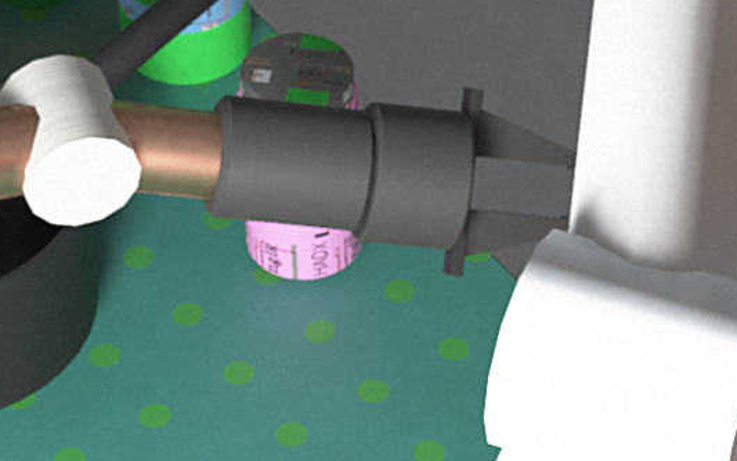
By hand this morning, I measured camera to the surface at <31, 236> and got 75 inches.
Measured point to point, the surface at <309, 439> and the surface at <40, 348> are 6 inches apart.
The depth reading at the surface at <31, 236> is 75 inches.
